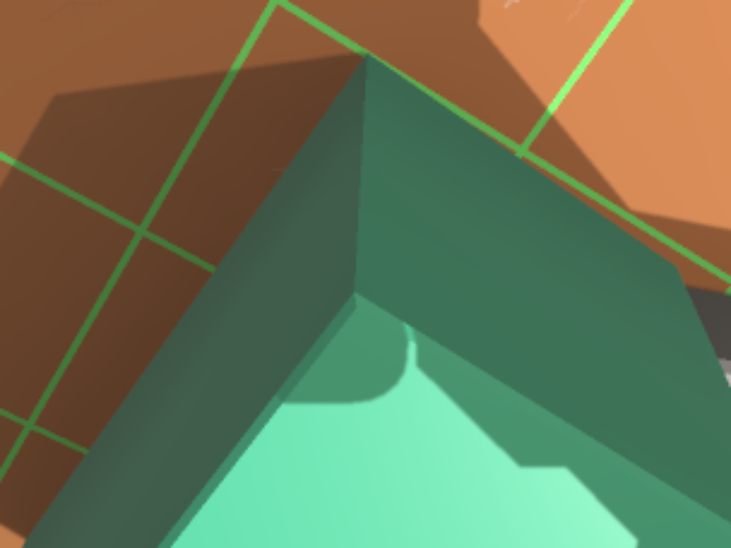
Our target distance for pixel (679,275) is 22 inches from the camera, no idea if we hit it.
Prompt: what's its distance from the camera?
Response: 6.9 inches.

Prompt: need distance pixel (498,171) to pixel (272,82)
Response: 1.3 inches.

